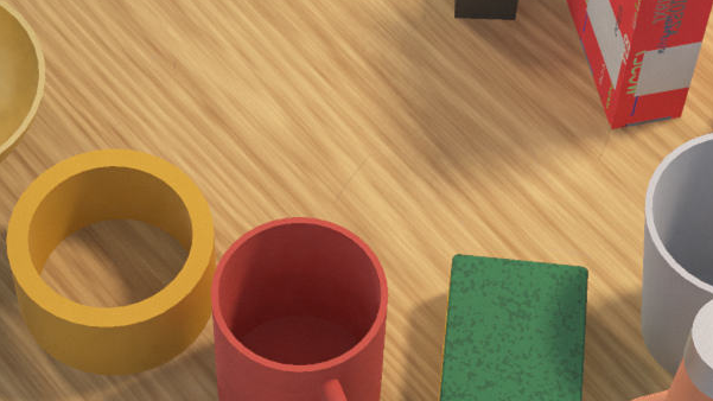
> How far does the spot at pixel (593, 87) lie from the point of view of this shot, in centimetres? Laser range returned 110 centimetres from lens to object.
110
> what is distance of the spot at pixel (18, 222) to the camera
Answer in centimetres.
99.1
